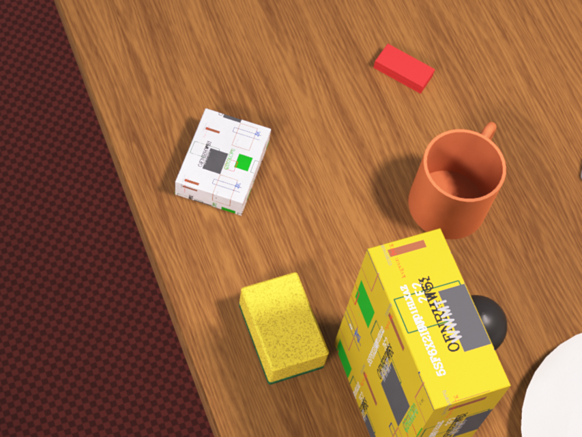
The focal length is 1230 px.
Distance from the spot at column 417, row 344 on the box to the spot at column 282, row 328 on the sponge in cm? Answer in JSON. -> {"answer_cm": 20.3}
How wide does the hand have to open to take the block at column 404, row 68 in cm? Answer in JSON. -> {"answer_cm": 3}
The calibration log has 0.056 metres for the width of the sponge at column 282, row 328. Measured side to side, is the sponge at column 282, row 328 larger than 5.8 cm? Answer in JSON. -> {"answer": false}
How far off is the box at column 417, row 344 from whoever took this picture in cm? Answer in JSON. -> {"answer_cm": 86.3}
